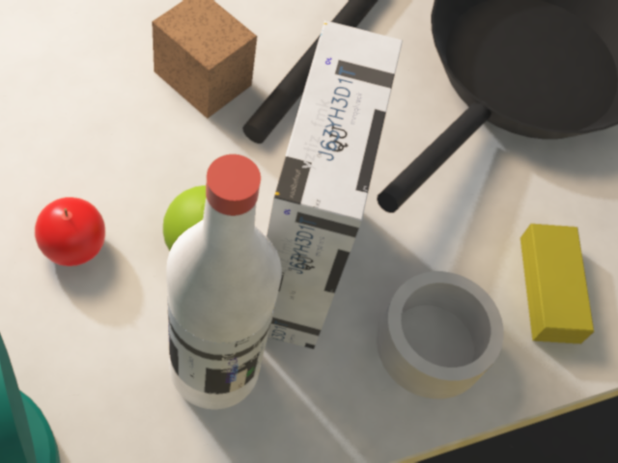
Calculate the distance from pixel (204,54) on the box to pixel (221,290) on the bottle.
roughly 329 millimeters
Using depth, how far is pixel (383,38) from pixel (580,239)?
roughly 331 millimeters
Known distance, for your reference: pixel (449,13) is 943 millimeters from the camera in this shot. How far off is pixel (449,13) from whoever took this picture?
943 millimeters
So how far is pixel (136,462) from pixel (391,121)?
roughly 416 millimeters
